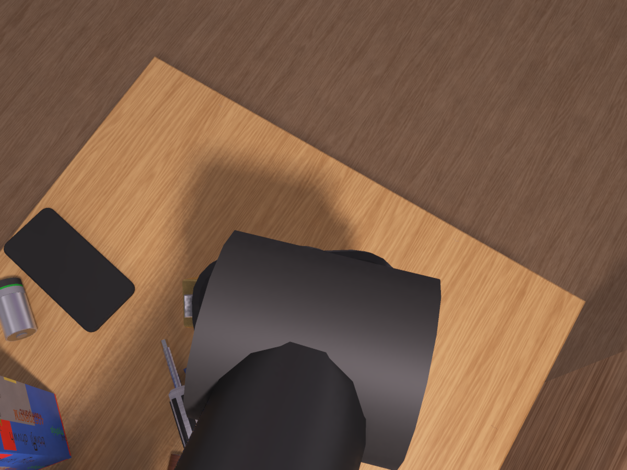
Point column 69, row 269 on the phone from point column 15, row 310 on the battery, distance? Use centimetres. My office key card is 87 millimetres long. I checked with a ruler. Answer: Looks like 7.3 cm.
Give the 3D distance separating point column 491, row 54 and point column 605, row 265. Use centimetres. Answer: I'd say 64.7 cm.
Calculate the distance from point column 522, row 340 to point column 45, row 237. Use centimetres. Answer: I'd say 54.4 cm.
